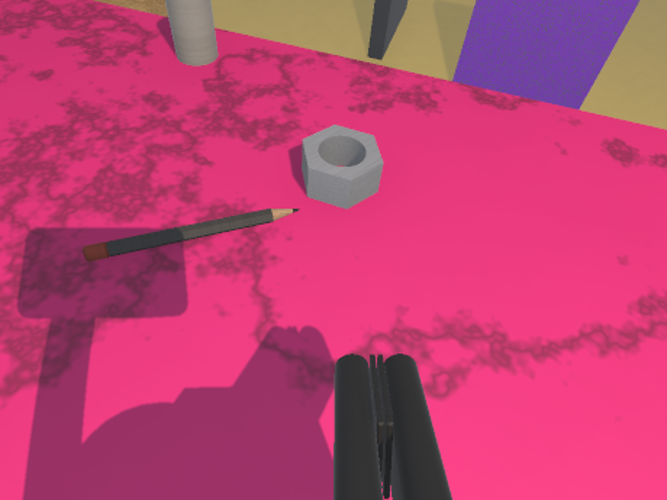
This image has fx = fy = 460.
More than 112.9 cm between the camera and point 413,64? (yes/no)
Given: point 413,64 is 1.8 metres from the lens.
Yes
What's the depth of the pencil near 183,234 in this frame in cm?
18.4
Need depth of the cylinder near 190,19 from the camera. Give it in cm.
25
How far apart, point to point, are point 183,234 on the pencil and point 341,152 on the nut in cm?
8.1
